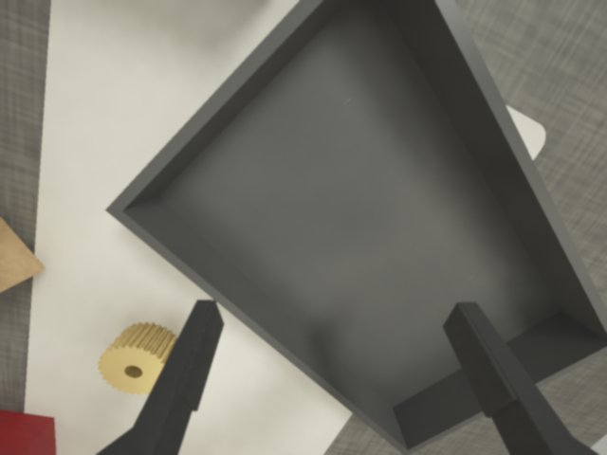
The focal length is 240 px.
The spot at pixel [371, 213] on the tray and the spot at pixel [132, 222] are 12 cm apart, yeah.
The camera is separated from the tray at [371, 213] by 14 cm.
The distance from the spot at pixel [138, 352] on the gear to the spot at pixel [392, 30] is 22 cm.
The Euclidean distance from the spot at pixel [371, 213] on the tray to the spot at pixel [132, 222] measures 12 cm.
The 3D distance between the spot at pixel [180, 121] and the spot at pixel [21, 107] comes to 8 cm.
